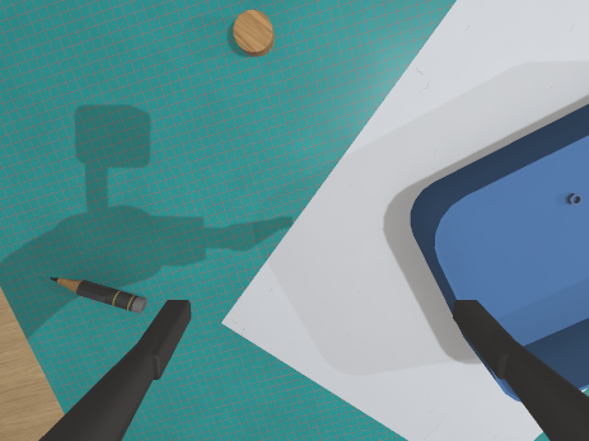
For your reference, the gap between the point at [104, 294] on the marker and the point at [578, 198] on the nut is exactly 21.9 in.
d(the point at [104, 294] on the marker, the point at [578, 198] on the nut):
21.9 in
